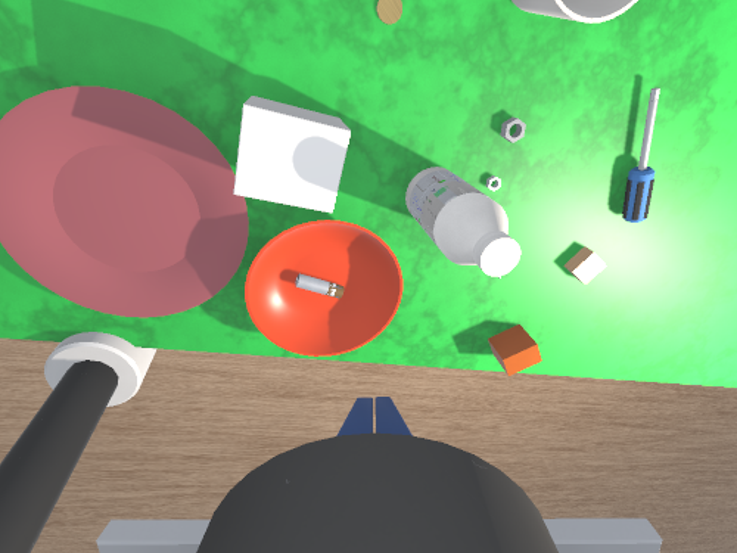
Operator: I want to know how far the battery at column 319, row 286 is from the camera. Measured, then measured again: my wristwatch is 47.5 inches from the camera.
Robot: 16.1 inches
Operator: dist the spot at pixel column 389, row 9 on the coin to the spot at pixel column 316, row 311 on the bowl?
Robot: 11.5 inches
